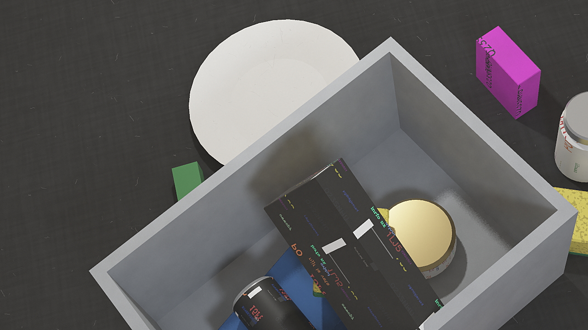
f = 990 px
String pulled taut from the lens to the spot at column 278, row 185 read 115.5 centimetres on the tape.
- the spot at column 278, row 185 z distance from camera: 115.5 centimetres.
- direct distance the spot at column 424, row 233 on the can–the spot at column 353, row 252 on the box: 21.1 centimetres.
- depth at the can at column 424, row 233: 115.4 centimetres.
